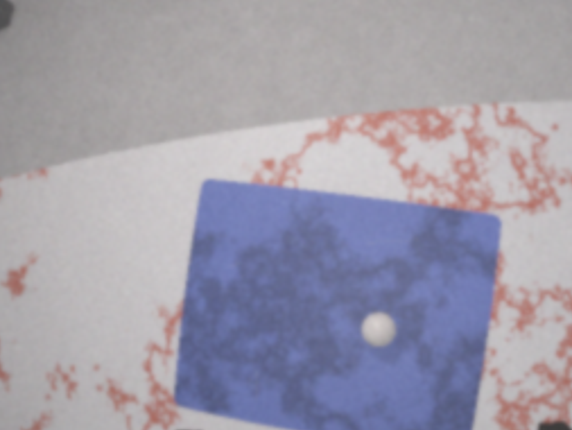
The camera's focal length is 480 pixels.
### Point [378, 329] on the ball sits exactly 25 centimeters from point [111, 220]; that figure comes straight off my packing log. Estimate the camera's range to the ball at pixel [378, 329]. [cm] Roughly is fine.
33

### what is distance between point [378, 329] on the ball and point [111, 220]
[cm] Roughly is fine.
25

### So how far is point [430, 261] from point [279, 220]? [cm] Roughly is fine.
12

